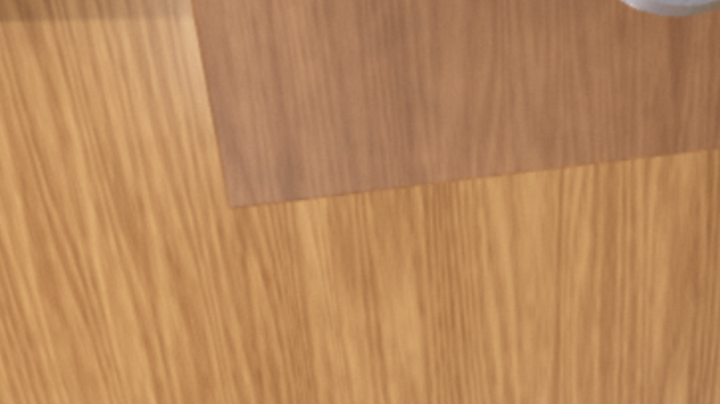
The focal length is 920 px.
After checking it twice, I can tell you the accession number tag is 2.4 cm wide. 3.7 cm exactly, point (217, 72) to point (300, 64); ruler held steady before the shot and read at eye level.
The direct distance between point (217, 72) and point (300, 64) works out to 3.7 cm.
